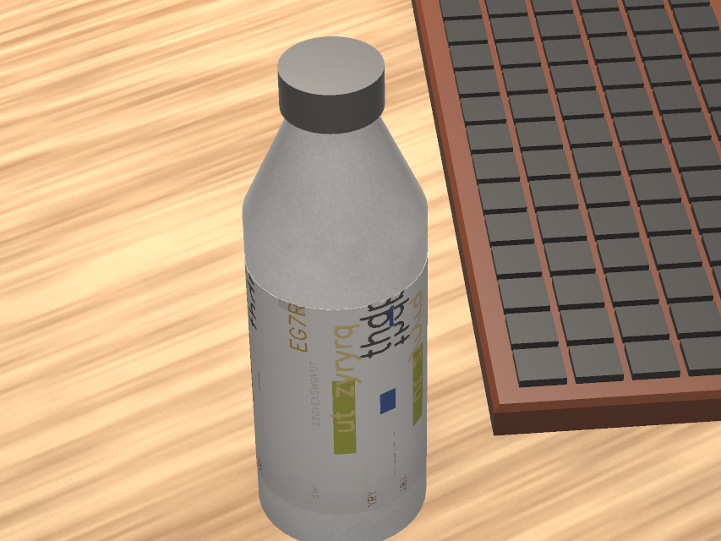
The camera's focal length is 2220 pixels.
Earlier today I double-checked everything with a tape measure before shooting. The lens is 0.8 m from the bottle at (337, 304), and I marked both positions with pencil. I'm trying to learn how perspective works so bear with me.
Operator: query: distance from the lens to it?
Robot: 0.8 m
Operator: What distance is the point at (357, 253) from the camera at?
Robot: around 0.789 m
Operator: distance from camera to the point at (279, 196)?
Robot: around 0.79 m
